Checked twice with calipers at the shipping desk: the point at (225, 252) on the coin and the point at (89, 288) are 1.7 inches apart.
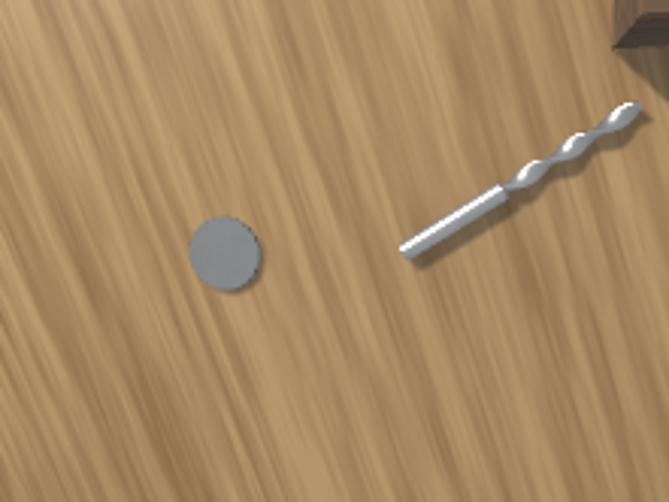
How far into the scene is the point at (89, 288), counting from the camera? The depth is 9.6 inches.
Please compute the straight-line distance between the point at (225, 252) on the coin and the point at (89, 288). 1.7 inches
